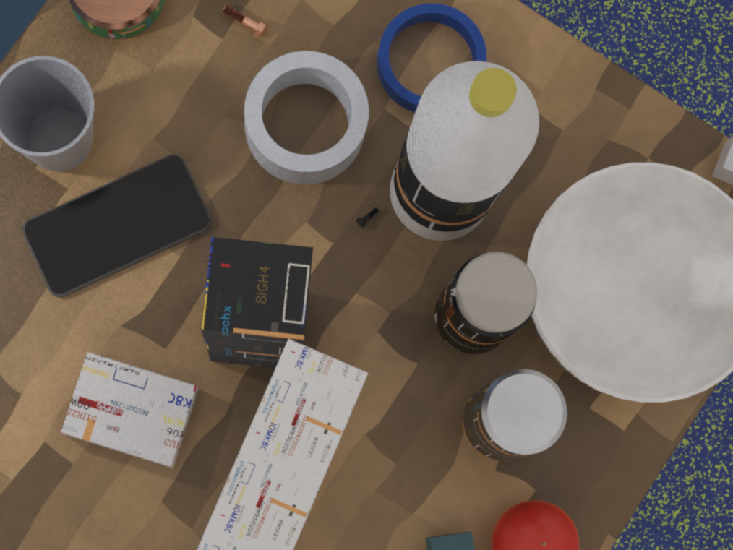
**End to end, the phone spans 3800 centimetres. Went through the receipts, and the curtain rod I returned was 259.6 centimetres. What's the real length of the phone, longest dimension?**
I think there's been a mix-up: it looks like 15.1 centimetres, not 3800 centimetres.

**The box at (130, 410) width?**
Approx. 9.7 centimetres

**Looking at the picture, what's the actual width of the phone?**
Approx. 7.4 centimetres

